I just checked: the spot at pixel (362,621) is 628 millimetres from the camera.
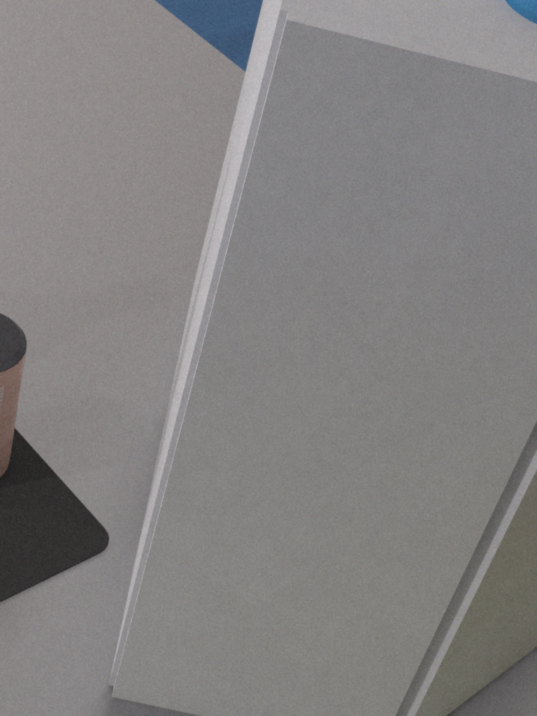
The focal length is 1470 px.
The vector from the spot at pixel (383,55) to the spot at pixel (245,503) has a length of 207 millimetres.
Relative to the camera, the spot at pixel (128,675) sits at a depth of 667 millimetres.
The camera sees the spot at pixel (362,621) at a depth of 628 millimetres.
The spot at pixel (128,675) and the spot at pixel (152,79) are 543 millimetres apart.
